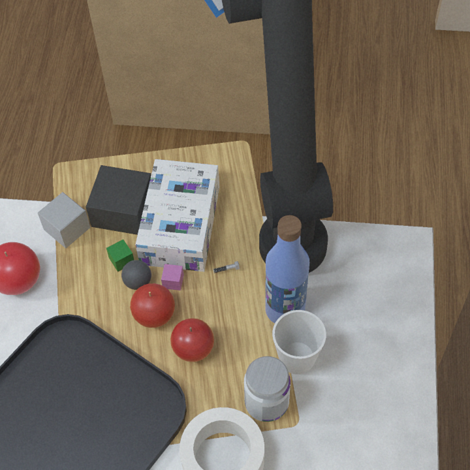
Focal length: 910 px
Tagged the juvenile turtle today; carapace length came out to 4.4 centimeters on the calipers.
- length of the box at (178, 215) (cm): 16.6
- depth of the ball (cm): 135
